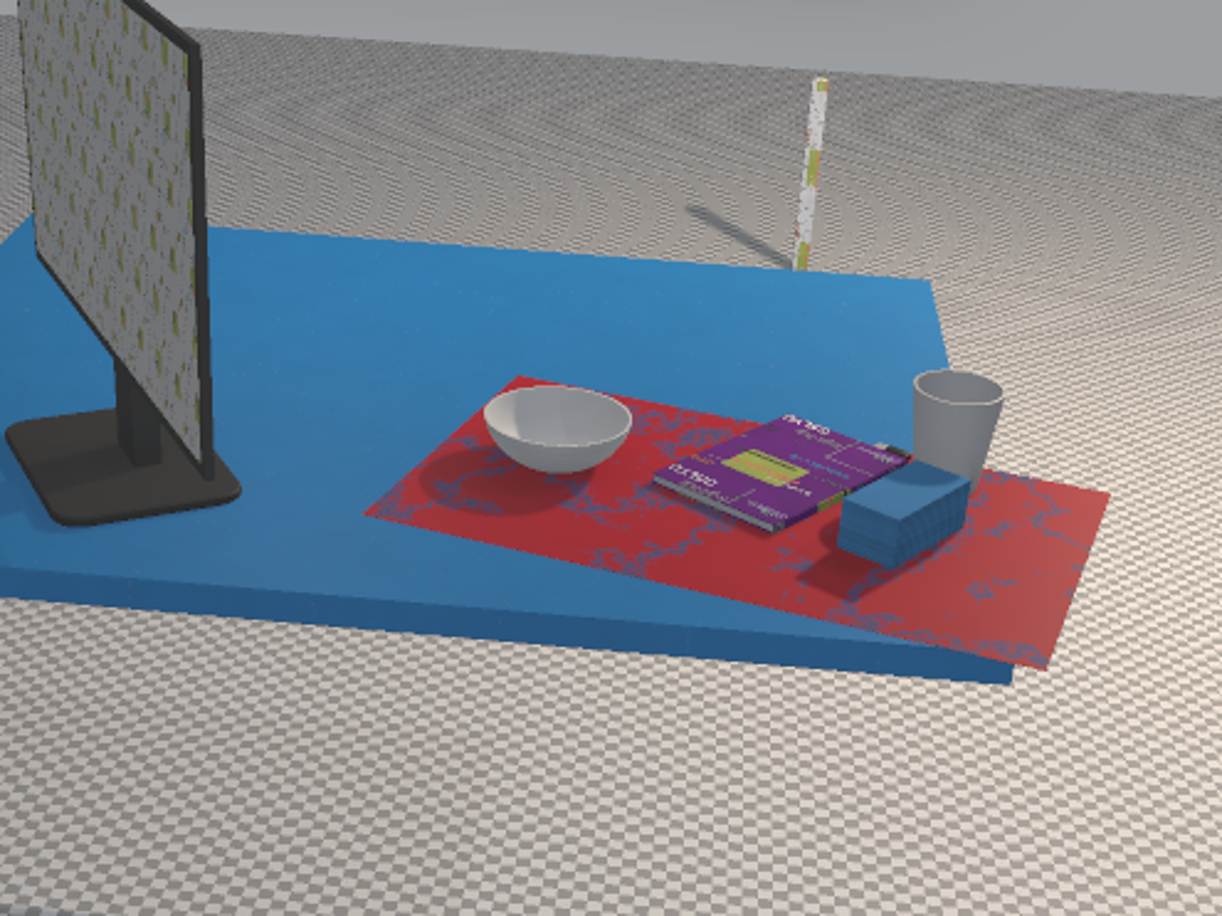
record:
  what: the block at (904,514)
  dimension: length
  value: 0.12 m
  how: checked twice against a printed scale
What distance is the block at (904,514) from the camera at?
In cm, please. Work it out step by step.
Real size = 12.0 cm (as stated)
Edges: (843, 547), (967, 479)
Size in the image = √((967 - 843)² + (547 - 479)²) = 141 px
Focal length ≈ 2040 px
Depth = focal length · real size / size in the image = 2040 · 12.0 / 141 = 173.6 cm
